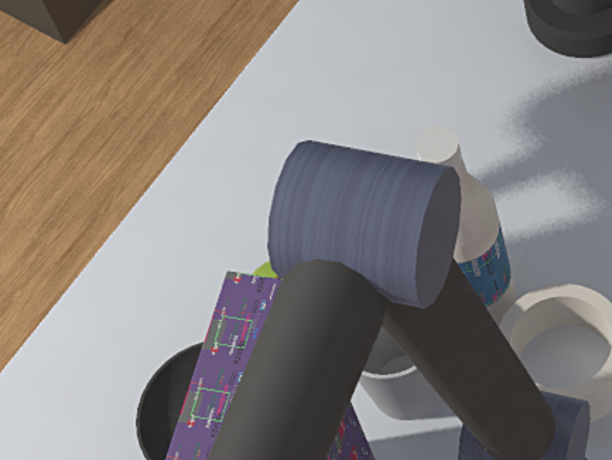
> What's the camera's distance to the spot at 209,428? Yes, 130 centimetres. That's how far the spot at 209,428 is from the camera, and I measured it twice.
130 centimetres
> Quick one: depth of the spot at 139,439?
160 centimetres
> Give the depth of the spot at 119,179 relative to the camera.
252 centimetres
